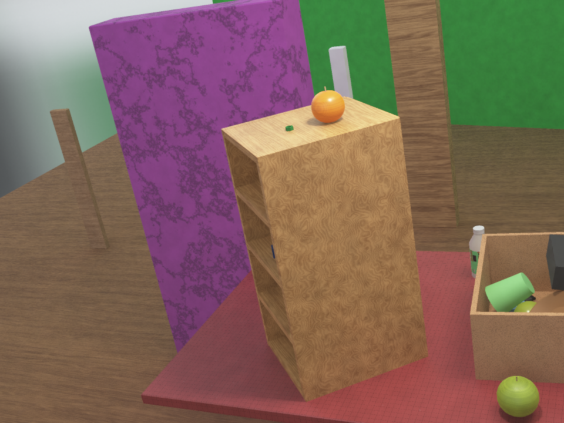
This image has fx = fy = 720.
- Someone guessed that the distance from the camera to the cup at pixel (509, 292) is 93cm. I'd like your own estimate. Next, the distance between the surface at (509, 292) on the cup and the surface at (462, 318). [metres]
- 0.18 m
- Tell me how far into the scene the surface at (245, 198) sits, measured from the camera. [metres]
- 1.65 m
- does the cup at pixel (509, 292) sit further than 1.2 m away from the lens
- Yes
